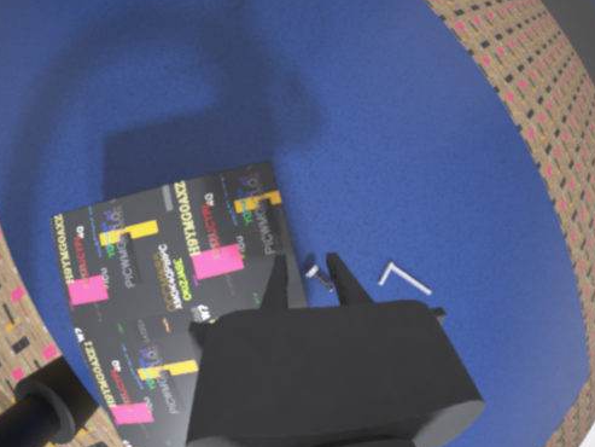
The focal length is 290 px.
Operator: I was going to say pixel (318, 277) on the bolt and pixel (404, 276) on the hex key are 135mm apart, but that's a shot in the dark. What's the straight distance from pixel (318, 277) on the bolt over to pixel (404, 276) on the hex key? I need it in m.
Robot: 0.1 meters
